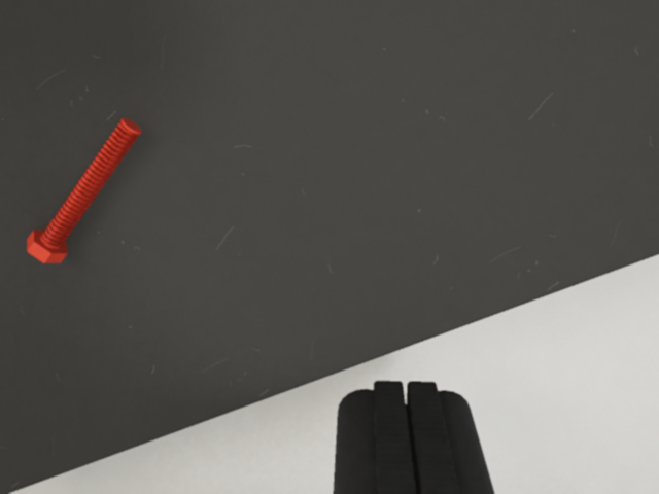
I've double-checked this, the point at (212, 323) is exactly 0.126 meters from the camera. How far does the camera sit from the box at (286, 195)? 0.116 meters.
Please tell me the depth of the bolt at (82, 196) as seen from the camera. 0.113 meters.
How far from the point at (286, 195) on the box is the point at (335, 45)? 0.028 meters.
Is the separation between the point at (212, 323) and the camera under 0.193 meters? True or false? True.
